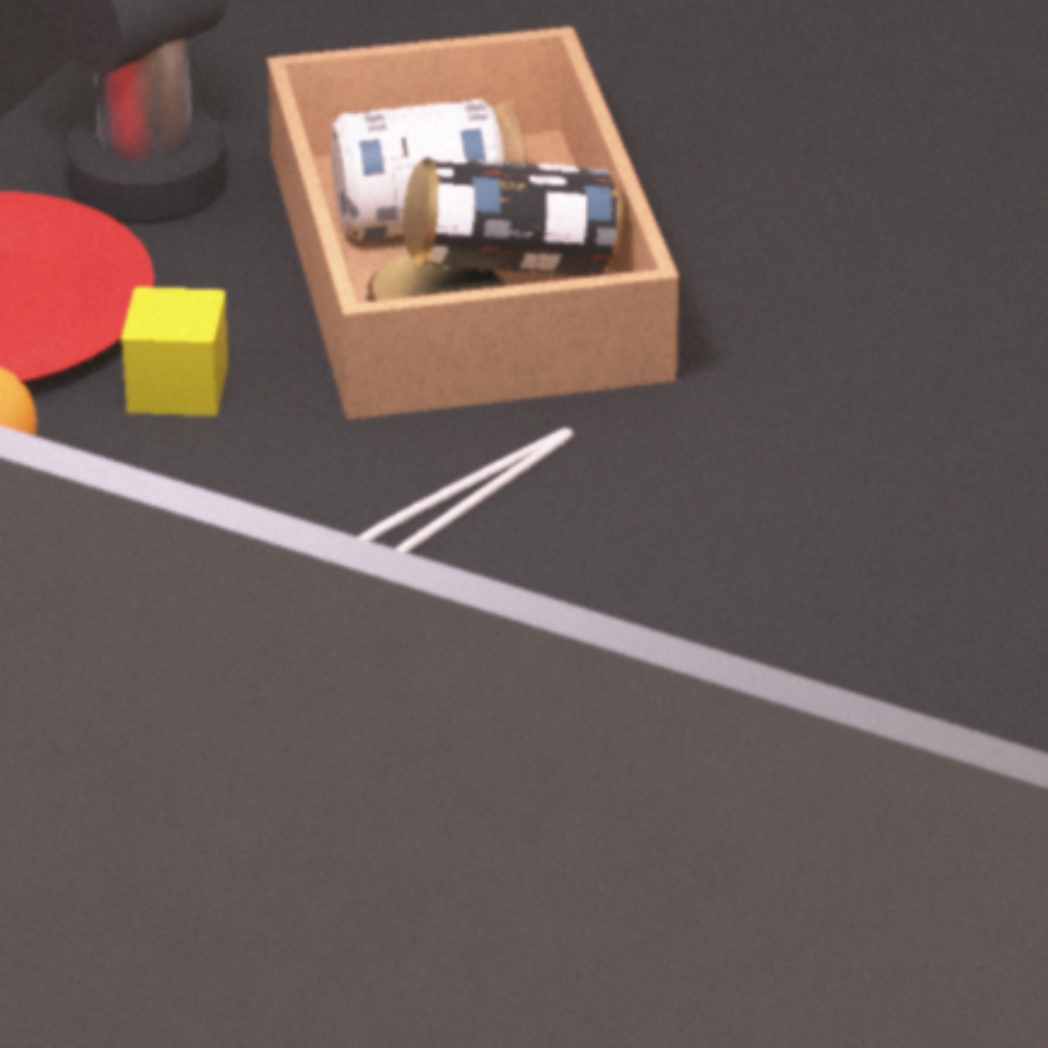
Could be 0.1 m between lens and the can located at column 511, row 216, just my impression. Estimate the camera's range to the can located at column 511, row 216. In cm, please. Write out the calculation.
Actual size ≈ 6.4 cm
Endpoints: (509, 269), (517, 163)
Size in the image = √((517 − 509)² + (269 − 163)²) = 106 px
Focal length ≈ 4100 px
Distance from the camera = focal length × actual size ÷ size in the image = 4100 × 6.4 ÷ 106 = 247.5 cm
